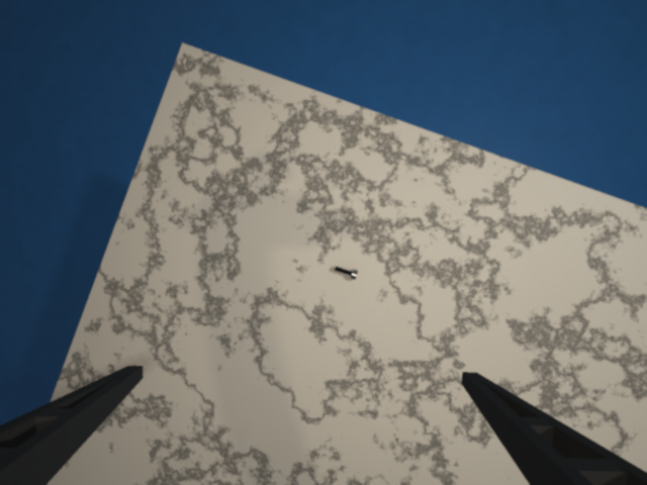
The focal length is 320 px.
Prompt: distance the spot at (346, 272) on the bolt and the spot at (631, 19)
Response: 60.3 inches

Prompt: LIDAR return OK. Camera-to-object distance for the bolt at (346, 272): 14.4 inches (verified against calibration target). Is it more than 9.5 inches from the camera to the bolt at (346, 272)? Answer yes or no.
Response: yes

